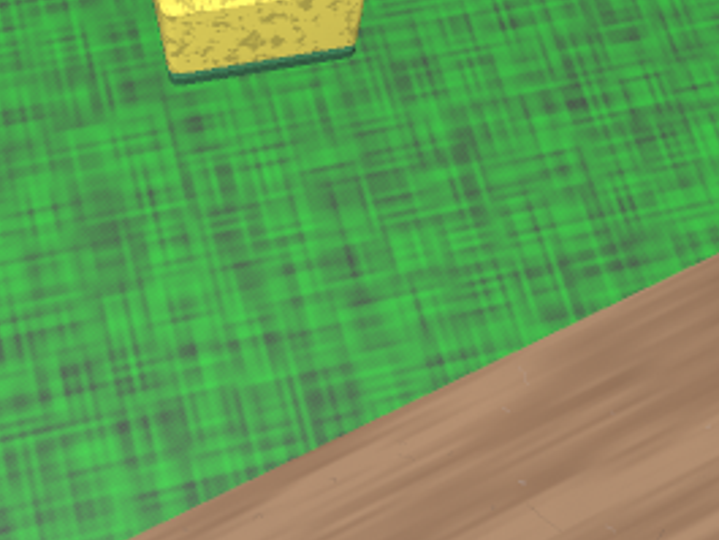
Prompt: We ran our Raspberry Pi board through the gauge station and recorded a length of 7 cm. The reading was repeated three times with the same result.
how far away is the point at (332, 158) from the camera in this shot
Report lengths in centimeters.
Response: Relative to the camera, the point at (332, 158) sits at a depth of 33 cm.

